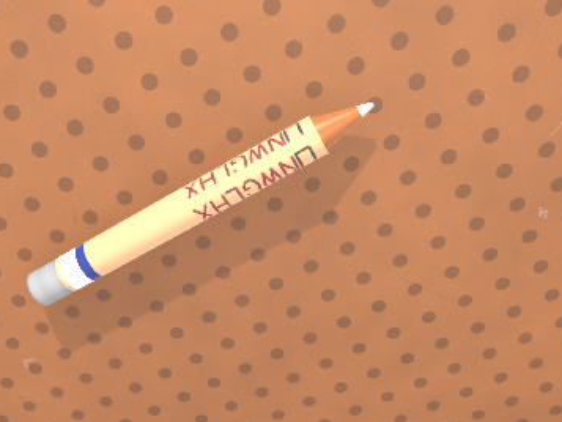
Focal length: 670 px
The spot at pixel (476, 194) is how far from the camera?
10.7 in
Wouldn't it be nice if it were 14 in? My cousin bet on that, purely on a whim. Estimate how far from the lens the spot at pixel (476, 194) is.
10.7 in
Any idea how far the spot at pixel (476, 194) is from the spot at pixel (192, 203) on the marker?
4.4 in
